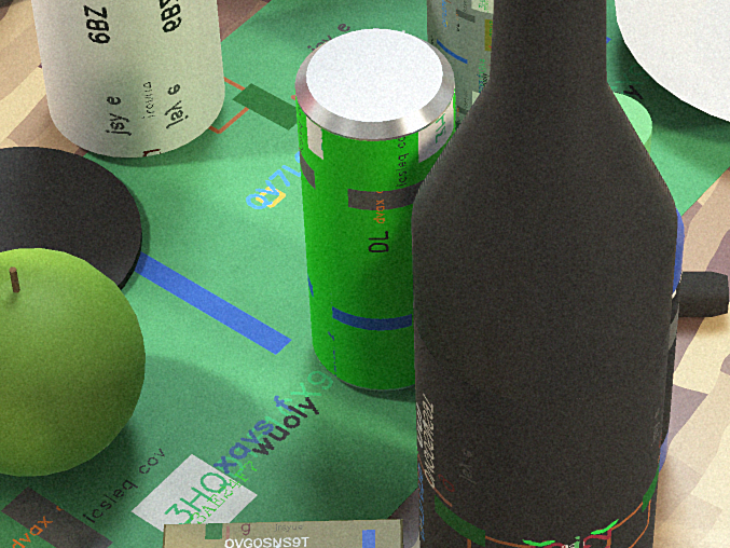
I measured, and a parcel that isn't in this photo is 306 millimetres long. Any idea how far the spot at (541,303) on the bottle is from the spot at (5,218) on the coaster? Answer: 344 millimetres.
